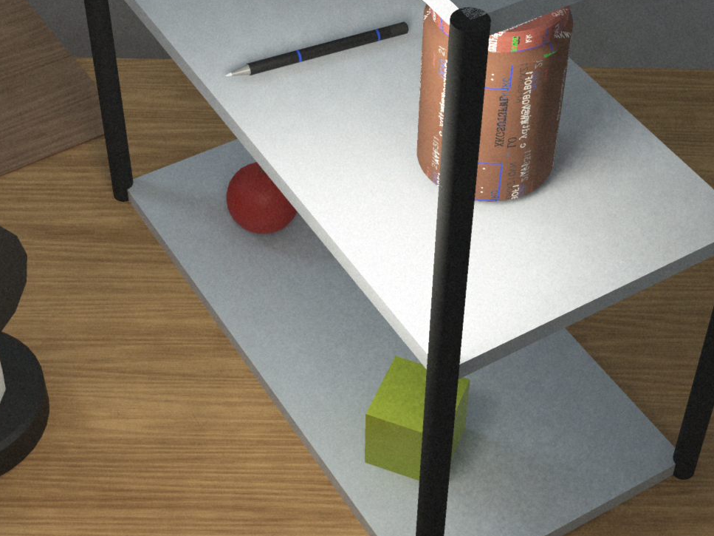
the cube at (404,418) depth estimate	107 centimeters
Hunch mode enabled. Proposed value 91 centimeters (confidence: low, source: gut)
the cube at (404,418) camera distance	107 centimeters
